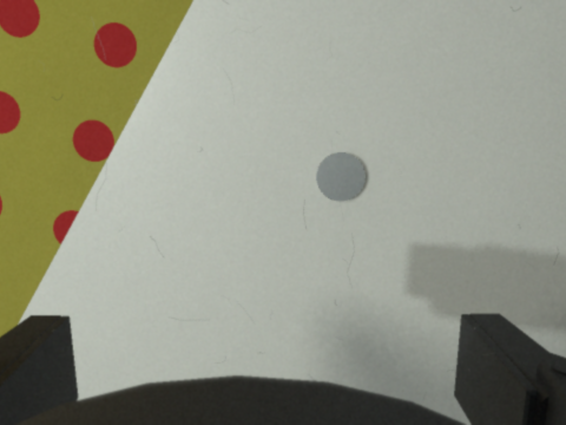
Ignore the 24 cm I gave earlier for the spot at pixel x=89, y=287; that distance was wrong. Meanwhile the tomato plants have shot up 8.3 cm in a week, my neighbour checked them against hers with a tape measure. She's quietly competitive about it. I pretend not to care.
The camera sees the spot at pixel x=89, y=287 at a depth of 23 cm.
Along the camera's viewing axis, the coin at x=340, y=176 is 21 cm out.
